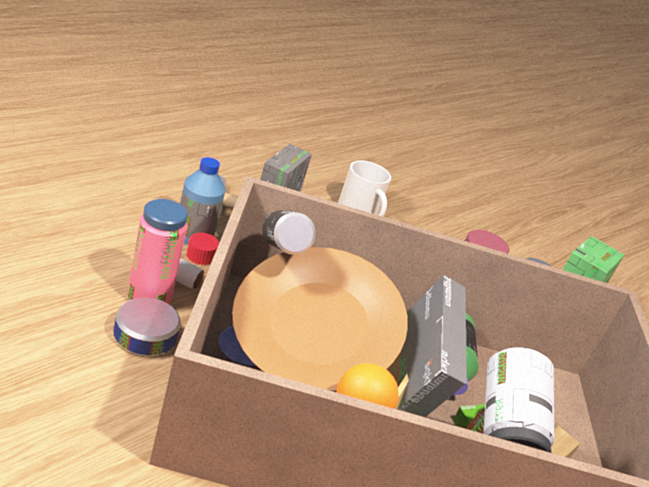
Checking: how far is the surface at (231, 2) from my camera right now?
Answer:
90 in.
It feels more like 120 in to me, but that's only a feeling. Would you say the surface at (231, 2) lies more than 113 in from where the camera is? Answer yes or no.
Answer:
No.
